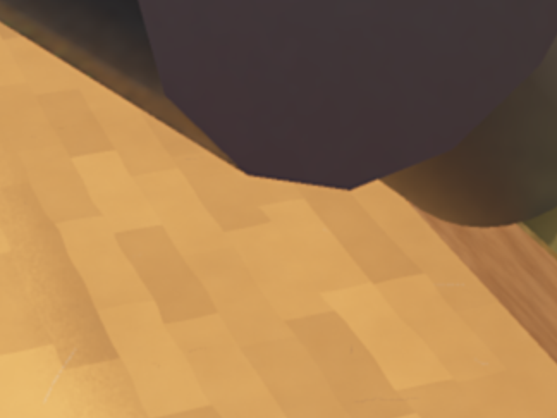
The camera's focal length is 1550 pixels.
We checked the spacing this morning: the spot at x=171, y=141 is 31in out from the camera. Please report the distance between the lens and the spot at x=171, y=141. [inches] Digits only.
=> 31
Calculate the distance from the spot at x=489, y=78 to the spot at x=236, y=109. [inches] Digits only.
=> 1.9
